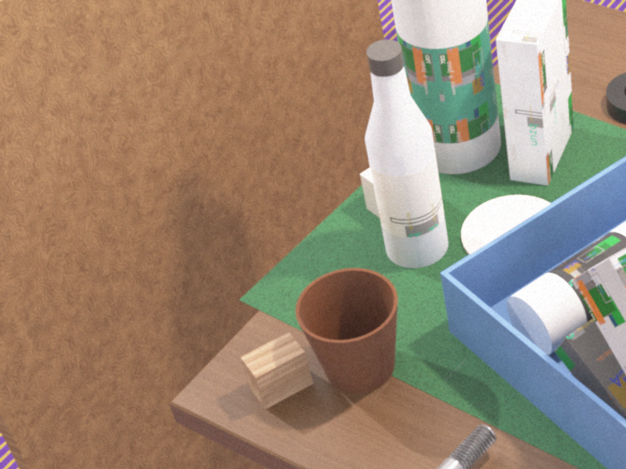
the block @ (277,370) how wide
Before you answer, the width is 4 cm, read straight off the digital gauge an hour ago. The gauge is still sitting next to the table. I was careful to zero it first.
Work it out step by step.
Actual span = 4.0 cm (given)
So the width is 4.0 cm.
